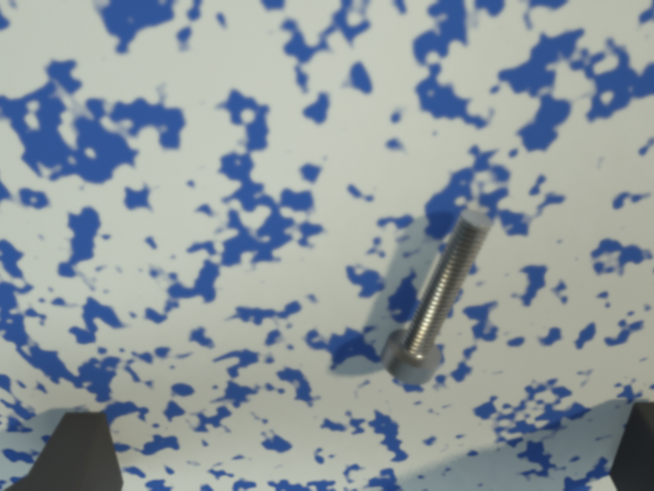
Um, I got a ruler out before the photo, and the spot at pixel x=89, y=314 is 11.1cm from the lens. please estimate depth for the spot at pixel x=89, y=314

11.1cm

